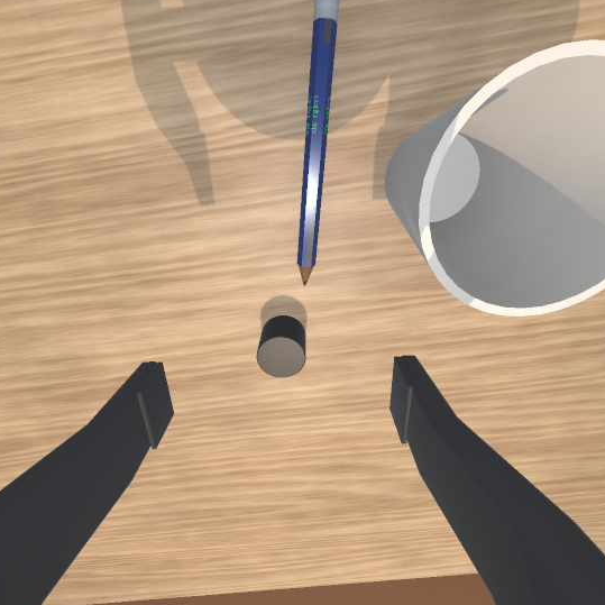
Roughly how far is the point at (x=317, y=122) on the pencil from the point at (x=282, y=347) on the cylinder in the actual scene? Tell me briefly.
Somewhere around 11.7 centimetres.

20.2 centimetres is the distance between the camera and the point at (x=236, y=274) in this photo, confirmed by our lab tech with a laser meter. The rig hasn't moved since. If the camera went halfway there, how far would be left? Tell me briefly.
It works out to 10.1 centimetres.

